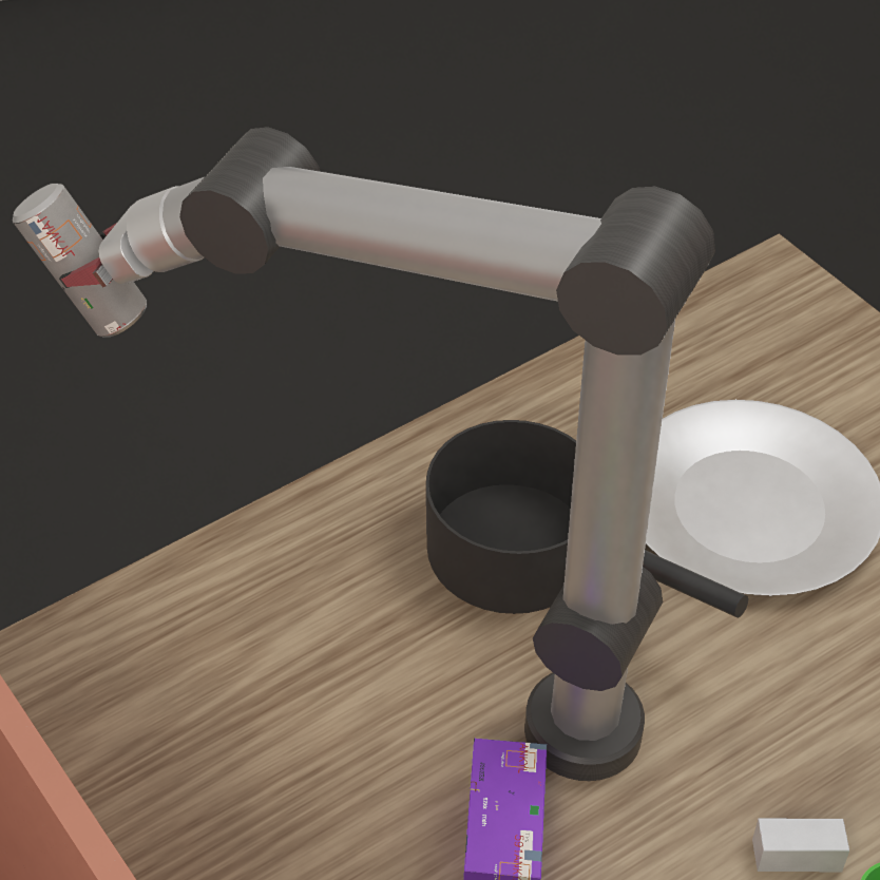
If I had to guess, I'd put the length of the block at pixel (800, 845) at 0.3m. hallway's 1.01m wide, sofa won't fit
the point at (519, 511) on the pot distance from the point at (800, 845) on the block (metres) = 0.45
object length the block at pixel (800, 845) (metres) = 0.08
